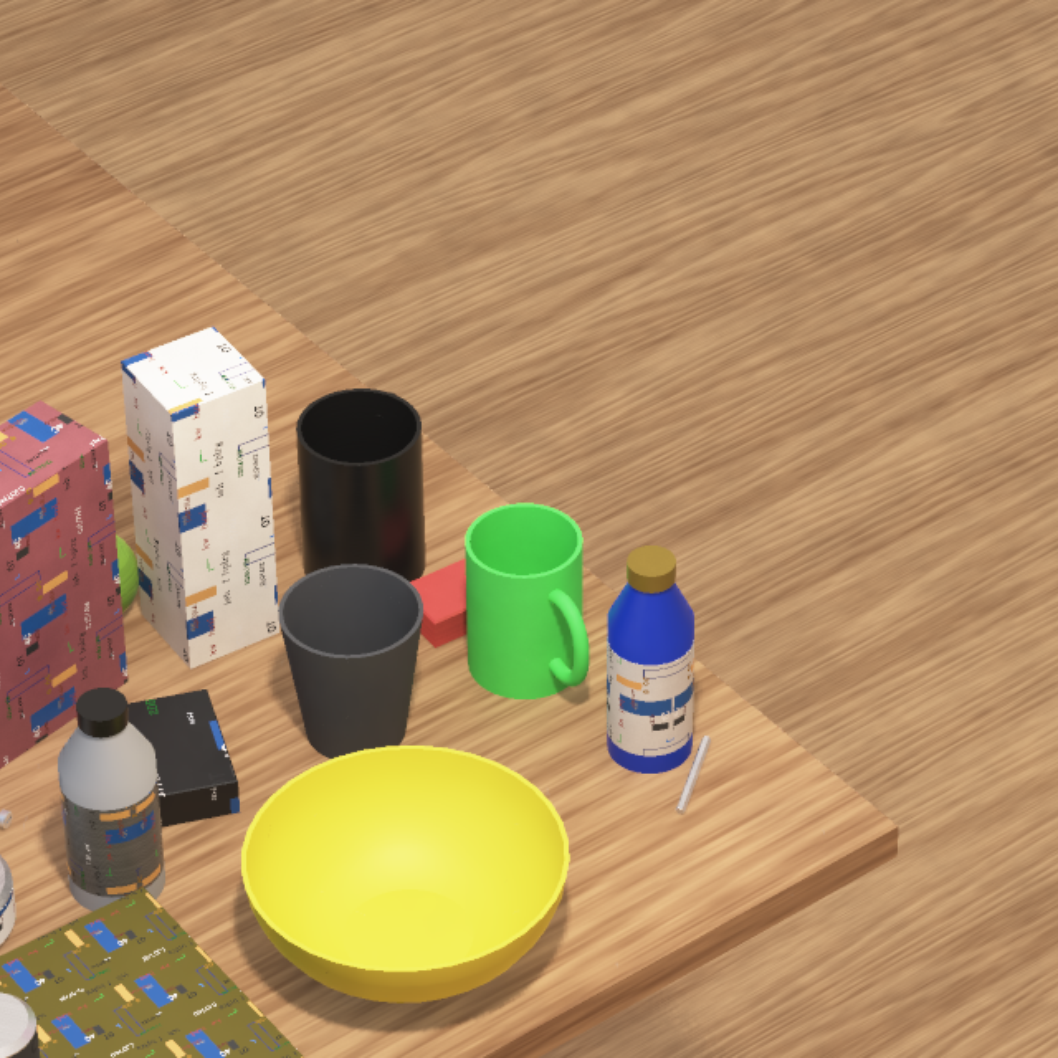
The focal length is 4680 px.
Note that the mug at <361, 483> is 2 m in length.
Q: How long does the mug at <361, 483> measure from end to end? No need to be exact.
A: It looks closer to 0.1 m, so I'd double-check that 2 m.
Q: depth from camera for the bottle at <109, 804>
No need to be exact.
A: 2.8 m
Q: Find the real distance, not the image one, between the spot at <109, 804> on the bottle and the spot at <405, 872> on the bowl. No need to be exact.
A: 0.2 m
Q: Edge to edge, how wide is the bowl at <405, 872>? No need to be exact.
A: 0.2 m
